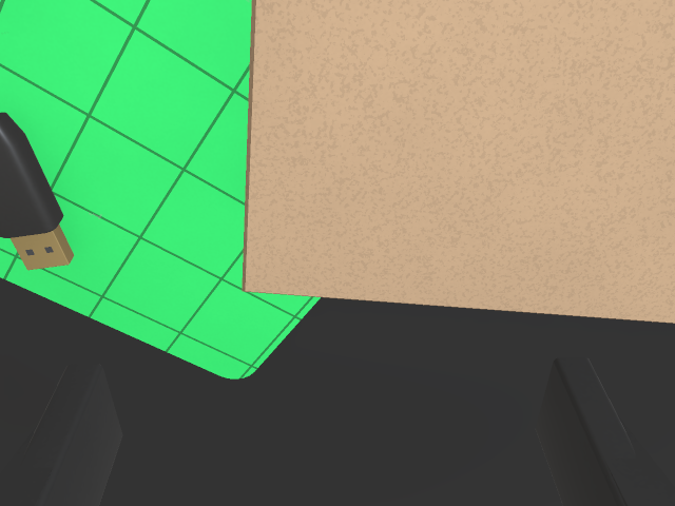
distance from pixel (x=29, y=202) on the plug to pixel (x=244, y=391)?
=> 0.092 m
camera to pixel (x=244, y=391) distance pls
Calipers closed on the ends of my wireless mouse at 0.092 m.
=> 0.207 m
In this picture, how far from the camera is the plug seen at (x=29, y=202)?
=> 0.152 m
